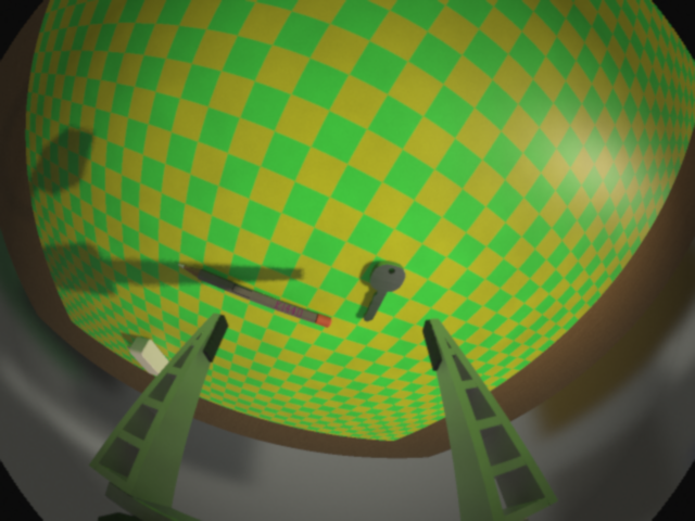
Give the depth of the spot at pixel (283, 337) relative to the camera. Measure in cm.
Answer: 17.4 centimetres
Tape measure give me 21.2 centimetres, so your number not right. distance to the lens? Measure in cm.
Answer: 21.2 centimetres
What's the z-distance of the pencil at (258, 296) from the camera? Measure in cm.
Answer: 17.5 centimetres
